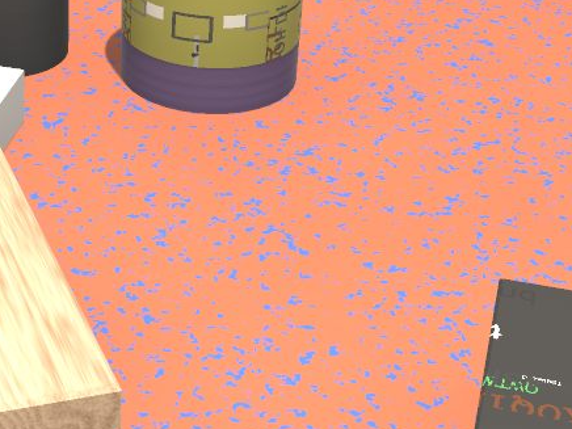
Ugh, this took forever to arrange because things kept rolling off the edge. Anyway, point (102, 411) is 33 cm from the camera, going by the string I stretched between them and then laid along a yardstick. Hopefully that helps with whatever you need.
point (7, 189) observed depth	38.7 cm.
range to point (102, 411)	33 cm.
